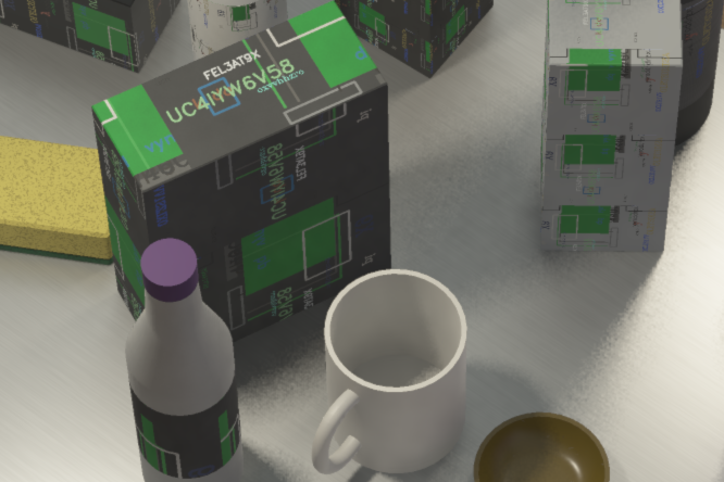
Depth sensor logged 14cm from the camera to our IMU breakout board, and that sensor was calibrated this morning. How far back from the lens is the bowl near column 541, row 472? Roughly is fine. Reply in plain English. 218cm or so.
